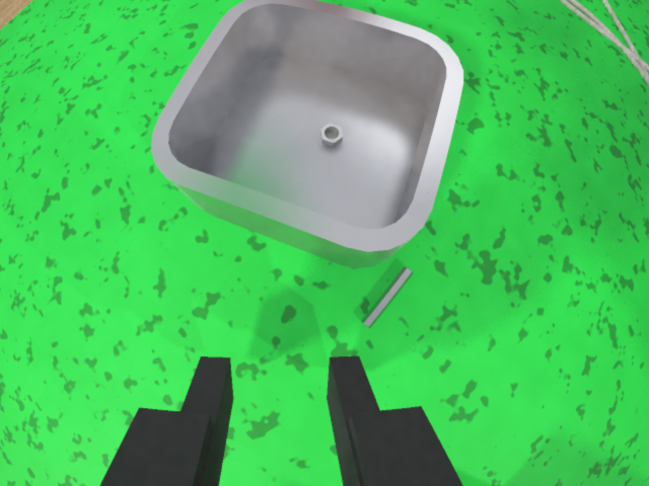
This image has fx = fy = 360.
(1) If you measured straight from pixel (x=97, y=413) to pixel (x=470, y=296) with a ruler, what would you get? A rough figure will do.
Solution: roughly 19 cm
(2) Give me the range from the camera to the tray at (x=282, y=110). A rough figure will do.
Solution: Around 17 cm.
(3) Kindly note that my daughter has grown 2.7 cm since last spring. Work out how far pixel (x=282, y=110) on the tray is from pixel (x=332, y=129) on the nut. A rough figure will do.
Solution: They're about 3 cm apart.
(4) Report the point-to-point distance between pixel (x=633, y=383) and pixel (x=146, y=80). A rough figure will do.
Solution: I'd say 34 cm.
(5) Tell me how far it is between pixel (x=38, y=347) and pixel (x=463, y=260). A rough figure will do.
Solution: I get 23 cm.
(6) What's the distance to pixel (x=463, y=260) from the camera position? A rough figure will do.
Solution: Its depth is about 16 cm.
